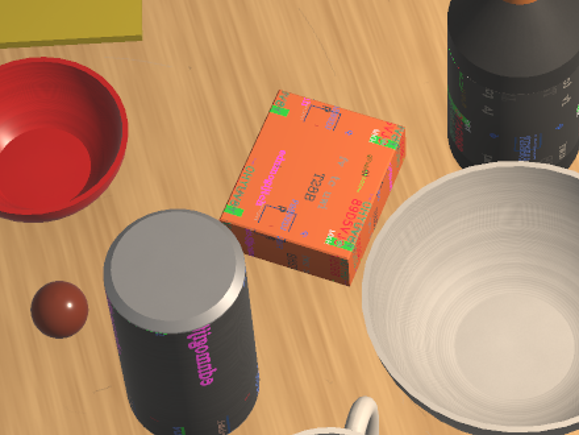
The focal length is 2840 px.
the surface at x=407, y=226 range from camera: 1.4 meters
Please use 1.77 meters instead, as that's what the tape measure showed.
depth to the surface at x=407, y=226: 1.77 meters
